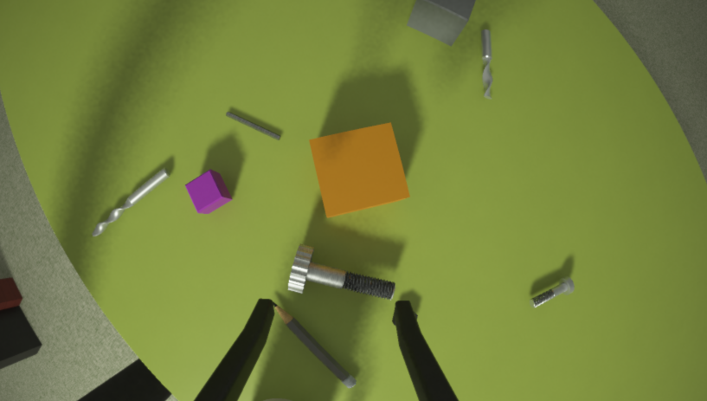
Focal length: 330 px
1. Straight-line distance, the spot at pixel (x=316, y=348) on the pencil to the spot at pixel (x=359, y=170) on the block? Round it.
Just about 15 cm.
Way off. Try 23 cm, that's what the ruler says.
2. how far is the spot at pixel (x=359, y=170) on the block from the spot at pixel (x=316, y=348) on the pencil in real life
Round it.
Straight line: 23 cm.
